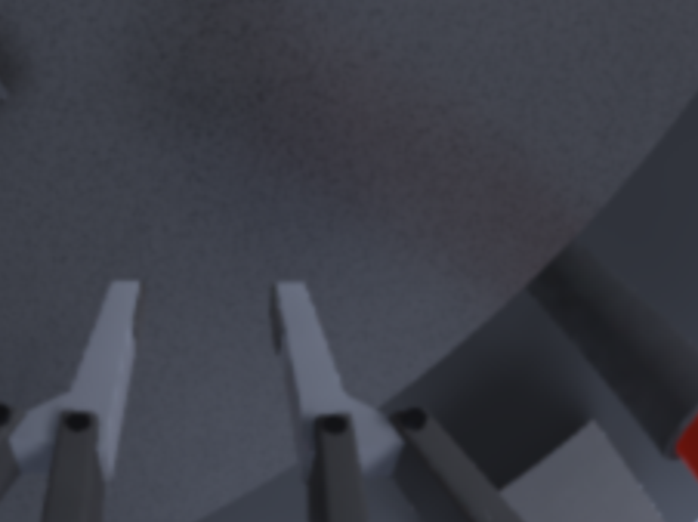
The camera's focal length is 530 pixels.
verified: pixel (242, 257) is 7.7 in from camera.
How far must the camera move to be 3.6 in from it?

4.1 in.

